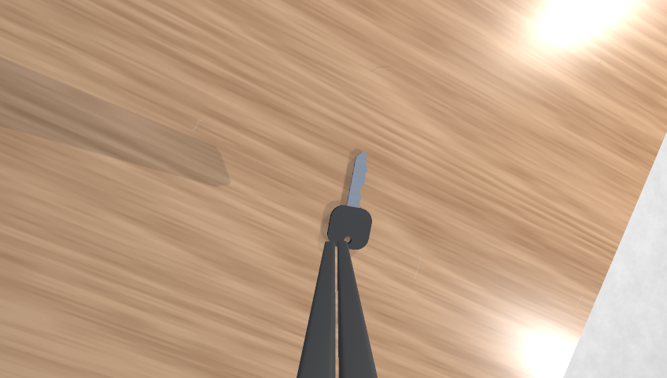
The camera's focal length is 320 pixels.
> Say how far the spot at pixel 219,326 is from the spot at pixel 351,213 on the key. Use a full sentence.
A straight line from the spot at pixel 351,213 on the key to the spot at pixel 219,326 would be 9 centimetres long.
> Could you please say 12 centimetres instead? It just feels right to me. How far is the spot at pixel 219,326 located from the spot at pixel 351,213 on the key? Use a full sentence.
Between the spot at pixel 351,213 on the key and the spot at pixel 219,326, the distance is 9 centimetres.
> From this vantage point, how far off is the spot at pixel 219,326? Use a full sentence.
The spot at pixel 219,326 is at a depth of 16 centimetres.
